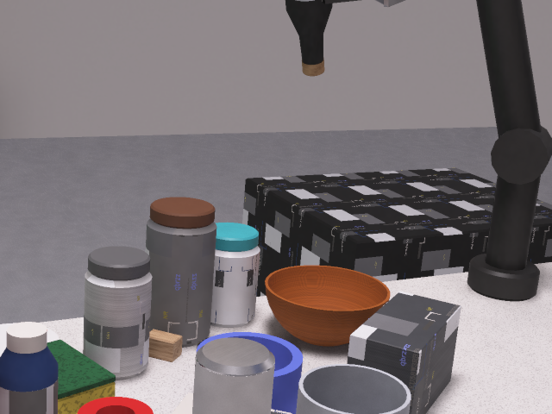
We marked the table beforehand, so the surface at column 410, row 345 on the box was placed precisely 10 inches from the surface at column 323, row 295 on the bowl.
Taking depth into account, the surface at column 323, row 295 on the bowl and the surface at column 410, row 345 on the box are 10 inches apart.
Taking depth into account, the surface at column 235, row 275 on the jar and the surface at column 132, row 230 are 111.7 inches apart.
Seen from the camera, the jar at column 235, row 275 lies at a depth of 37.3 inches.
